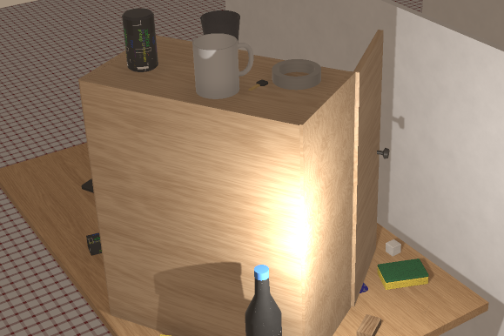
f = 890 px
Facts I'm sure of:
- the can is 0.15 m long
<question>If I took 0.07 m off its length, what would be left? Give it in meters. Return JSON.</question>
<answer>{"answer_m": 0.08}</answer>
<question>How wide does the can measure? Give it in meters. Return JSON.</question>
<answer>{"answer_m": 0.07}</answer>
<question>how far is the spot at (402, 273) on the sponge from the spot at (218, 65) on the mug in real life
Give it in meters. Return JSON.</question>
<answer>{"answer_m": 0.93}</answer>
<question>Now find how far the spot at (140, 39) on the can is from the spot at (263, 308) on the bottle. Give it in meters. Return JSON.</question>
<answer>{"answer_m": 0.7}</answer>
